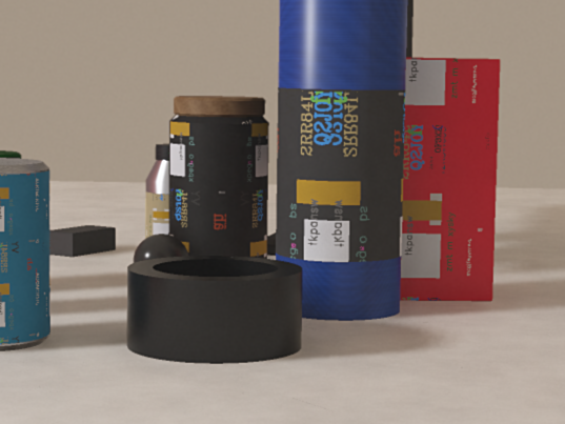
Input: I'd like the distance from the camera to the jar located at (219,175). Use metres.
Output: Estimated at 1.114 m.
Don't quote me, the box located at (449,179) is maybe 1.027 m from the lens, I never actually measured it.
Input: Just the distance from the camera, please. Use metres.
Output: Maybe 1.032 m.
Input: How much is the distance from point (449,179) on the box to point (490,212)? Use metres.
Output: Roughly 0.039 m in a straight line.
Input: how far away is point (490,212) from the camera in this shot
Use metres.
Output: Its depth is about 1.035 m.
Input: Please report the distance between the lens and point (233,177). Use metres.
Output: The depth is 1.116 m.
